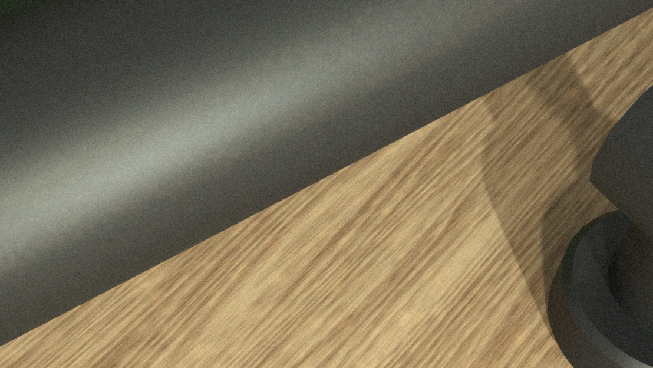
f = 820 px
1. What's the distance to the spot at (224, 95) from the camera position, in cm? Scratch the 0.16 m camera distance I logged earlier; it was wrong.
Around 13.1 centimeters.
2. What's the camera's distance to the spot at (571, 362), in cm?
That's 37.5 centimeters.
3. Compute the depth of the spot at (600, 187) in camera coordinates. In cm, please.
Its depth is about 32.7 centimeters.
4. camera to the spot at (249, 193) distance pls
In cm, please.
The camera is 14.3 centimeters from the spot at (249, 193).
